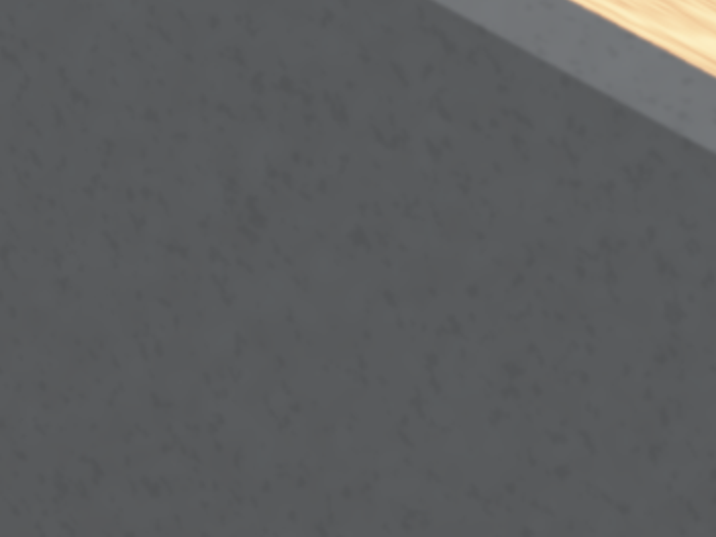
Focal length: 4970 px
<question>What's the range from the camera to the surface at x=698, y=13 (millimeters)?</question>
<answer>2087</answer>
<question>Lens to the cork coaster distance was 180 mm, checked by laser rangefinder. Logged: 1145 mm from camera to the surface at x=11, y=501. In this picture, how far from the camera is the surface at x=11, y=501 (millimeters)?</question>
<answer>1145</answer>
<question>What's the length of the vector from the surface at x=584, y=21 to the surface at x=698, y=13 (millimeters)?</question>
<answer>1137</answer>
